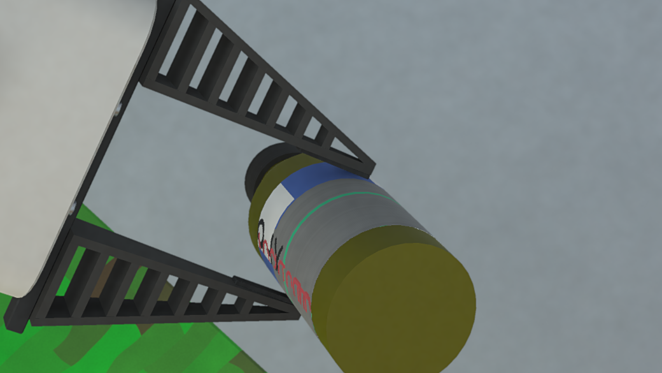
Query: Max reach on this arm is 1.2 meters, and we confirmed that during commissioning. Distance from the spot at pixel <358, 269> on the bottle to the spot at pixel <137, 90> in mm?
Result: 1318 mm
